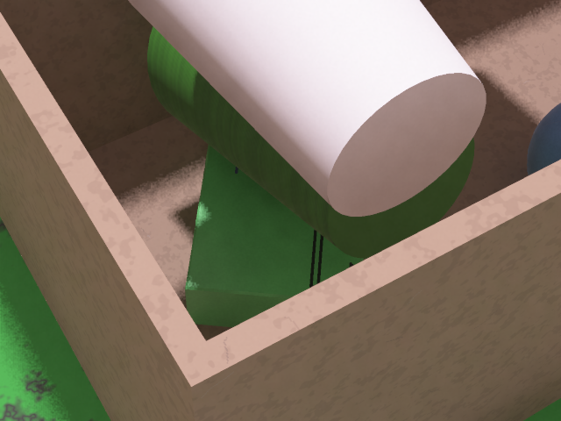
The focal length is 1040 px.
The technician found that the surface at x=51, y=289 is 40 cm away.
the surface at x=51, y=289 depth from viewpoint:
40 cm
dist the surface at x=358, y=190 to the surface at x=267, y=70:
4.2 cm
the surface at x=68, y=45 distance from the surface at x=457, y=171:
16.8 cm
